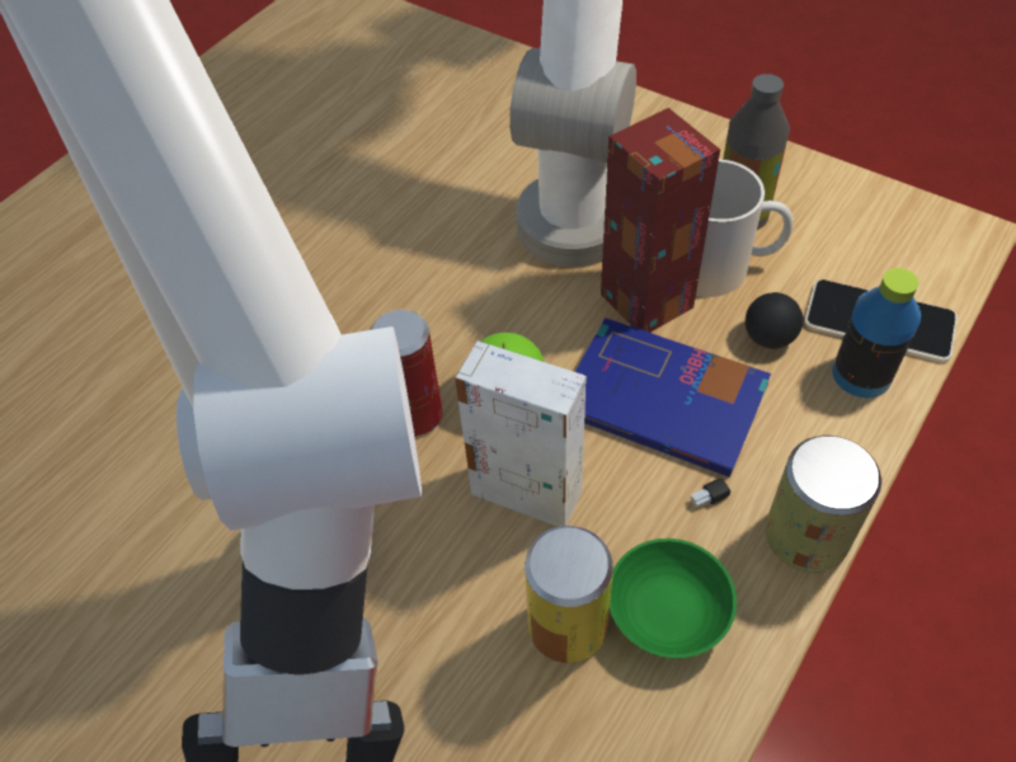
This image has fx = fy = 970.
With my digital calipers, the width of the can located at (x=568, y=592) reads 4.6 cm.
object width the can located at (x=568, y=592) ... 4.6 cm.
